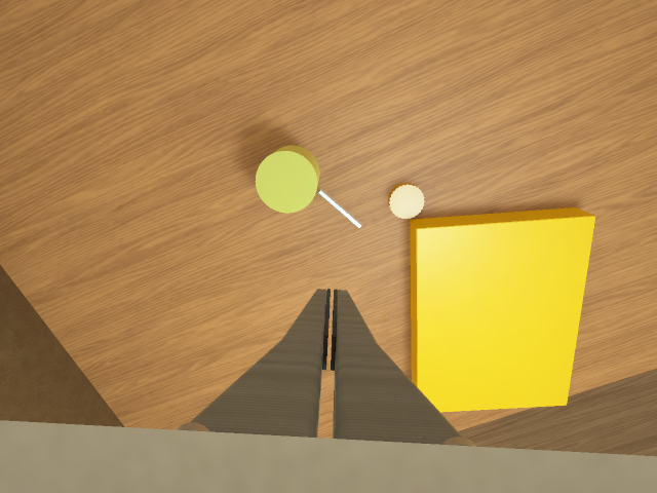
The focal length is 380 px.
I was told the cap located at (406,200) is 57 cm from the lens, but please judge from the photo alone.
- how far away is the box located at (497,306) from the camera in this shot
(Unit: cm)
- It's 45.4 cm away.
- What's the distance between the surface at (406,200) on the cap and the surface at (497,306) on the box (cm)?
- Approximately 16.6 cm.
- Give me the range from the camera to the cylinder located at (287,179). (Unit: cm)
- I'd say 38 cm.
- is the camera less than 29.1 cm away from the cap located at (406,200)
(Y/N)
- N
